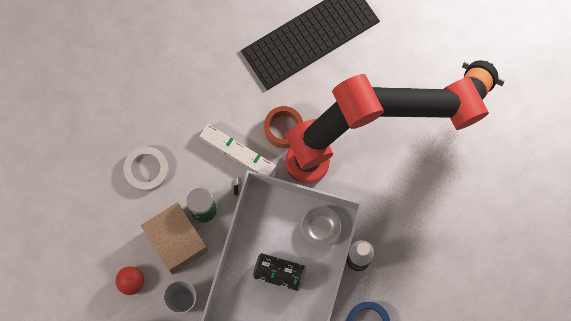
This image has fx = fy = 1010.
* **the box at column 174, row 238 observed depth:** 2.5 metres
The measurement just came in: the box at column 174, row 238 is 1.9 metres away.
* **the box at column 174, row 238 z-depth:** 1.9 metres
